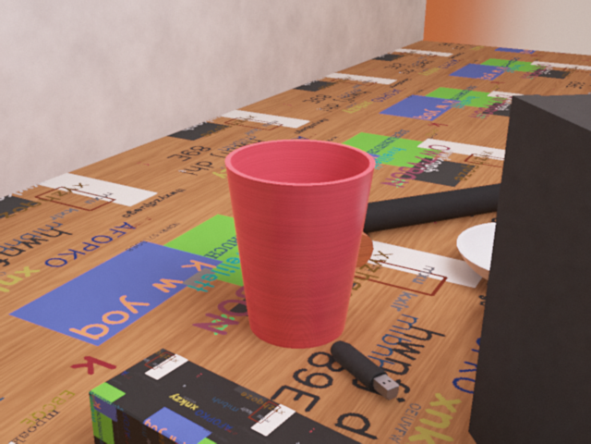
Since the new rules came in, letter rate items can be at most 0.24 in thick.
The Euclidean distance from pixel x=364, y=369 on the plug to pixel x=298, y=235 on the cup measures 3.2 in.
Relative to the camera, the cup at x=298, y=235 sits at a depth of 15.3 in.
